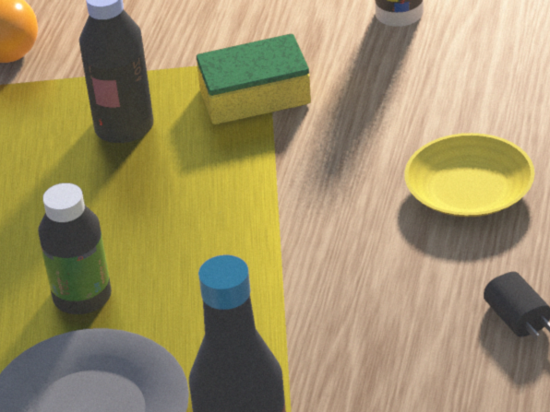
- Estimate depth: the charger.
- 1.26 m
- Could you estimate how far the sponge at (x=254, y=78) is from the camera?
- 1.47 m
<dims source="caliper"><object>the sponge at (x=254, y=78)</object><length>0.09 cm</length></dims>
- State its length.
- Roughly 0.09 m. The 0.09 cm figure must have the wrong number or unit.
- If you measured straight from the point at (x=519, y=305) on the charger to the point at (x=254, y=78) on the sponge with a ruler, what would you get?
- 0.34 m
